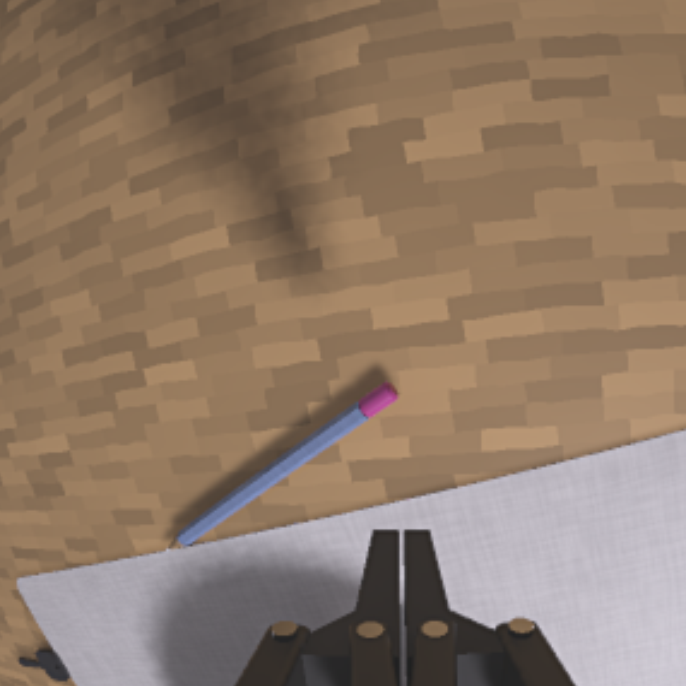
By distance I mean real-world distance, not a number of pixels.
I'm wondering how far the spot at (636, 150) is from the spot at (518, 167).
4.1 cm

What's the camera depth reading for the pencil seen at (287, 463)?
20.4 cm

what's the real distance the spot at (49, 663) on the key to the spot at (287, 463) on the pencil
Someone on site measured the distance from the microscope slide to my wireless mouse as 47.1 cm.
26 cm

